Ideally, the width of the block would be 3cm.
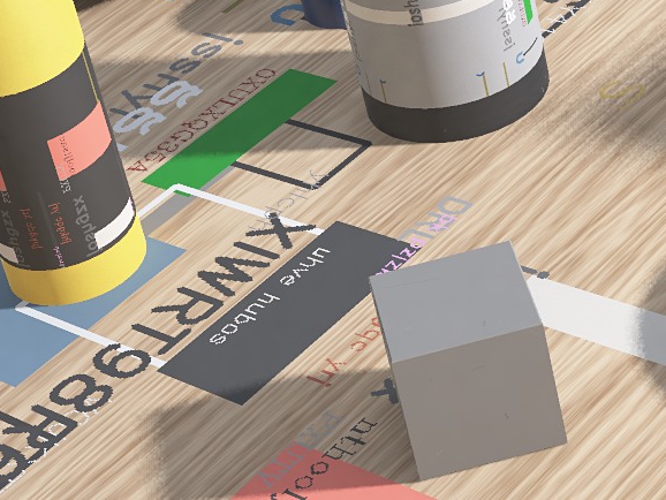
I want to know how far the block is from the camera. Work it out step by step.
Actual size ≈ 4.5 cm
Endpoints: (393, 379), (545, 339)
Apparent size = √((545 − 393)² + (379 − 339)²) = 157 px
Focal length ≈ 2260 px
Depth = focal length × actual size ÷ apparent size = 2260 × 4.5 ÷ 157 = 64.8 cm
